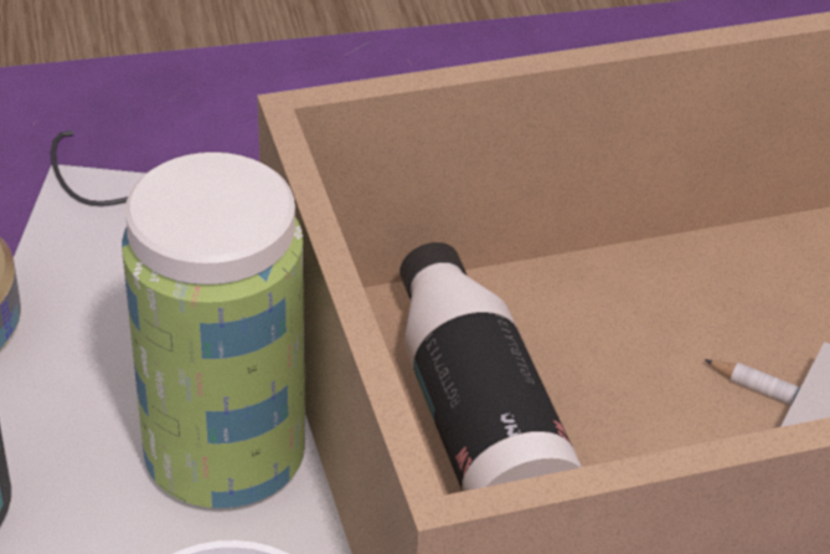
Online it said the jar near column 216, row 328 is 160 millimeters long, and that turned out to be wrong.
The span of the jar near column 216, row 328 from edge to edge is 70 millimeters.
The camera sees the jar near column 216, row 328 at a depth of 725 millimeters.
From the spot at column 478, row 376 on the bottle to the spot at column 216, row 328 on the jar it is 129 millimeters.
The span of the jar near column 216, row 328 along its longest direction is 157 millimeters.
